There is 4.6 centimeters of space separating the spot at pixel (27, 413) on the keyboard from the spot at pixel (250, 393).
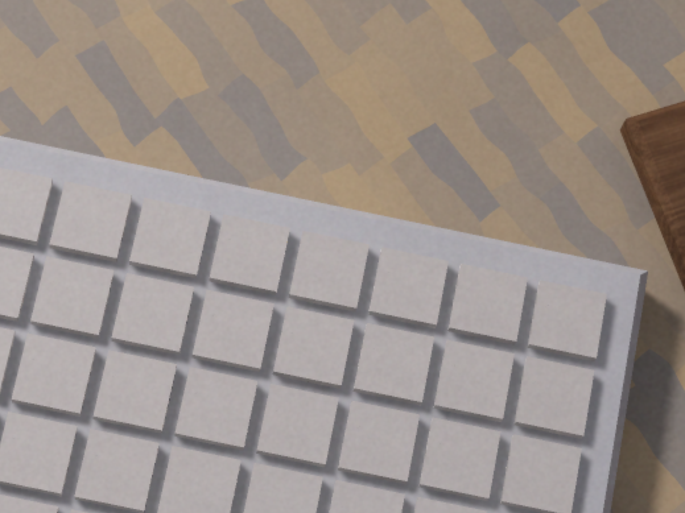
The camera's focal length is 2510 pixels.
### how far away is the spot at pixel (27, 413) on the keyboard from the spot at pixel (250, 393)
4.6 centimeters

